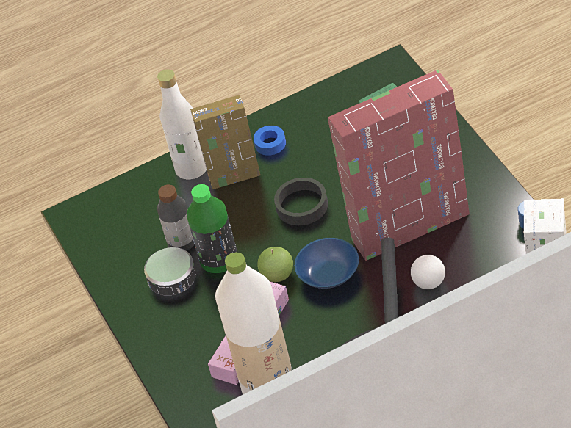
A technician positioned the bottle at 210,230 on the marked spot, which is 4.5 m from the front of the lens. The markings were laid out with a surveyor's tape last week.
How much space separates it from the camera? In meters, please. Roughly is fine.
4.5

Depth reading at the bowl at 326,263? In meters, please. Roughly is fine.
4.6

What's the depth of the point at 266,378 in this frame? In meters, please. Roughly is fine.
4.3

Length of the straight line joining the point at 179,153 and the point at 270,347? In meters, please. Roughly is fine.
0.7

